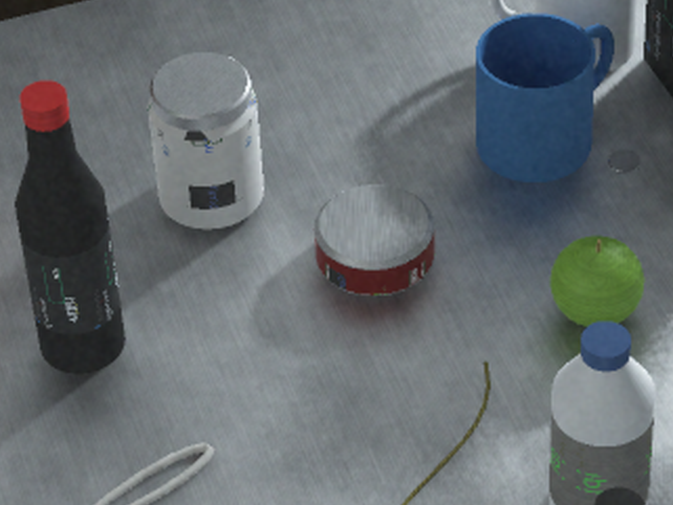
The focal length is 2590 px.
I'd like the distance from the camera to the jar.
1.82 m

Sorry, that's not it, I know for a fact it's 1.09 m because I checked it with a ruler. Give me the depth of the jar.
1.09 m

